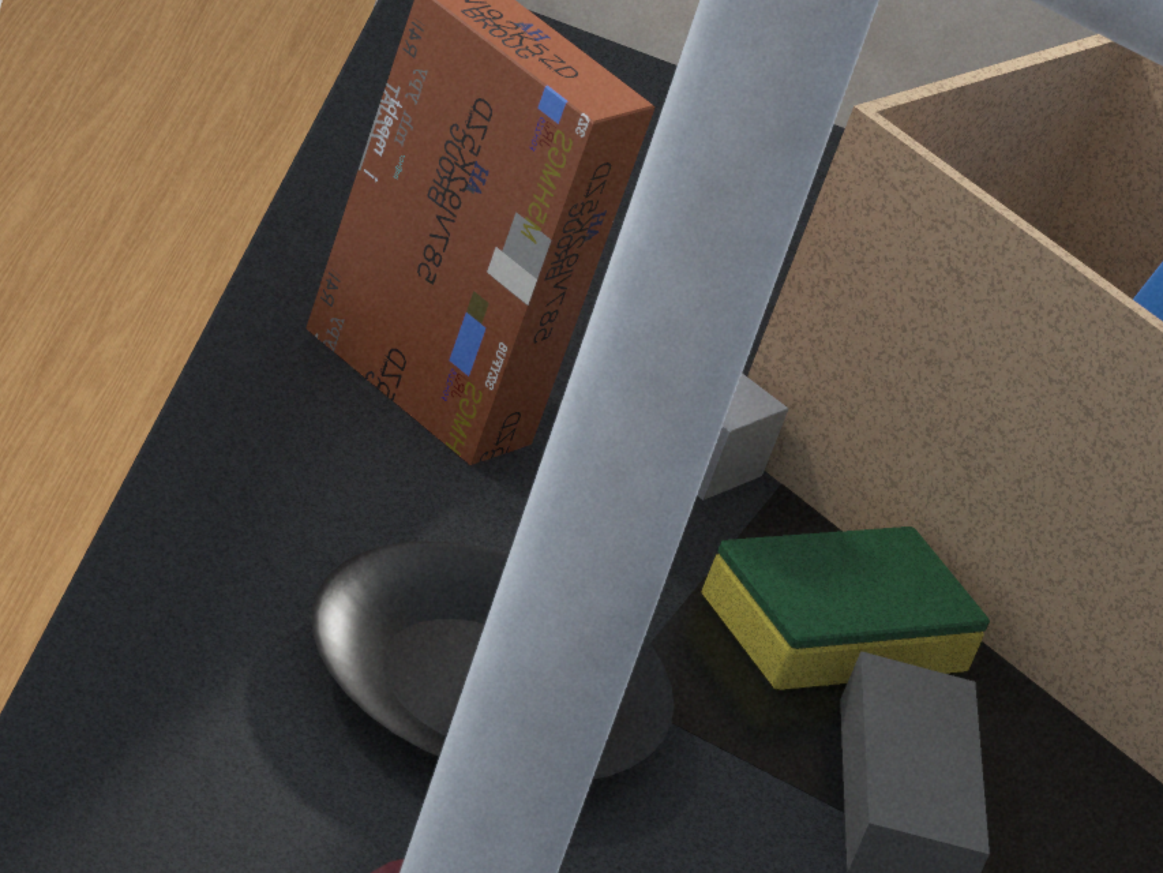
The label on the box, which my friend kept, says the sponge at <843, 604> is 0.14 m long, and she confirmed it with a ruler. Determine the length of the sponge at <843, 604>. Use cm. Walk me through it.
Actual span ≈ 14.0 cm, as given
So the length is 14.0 cm.
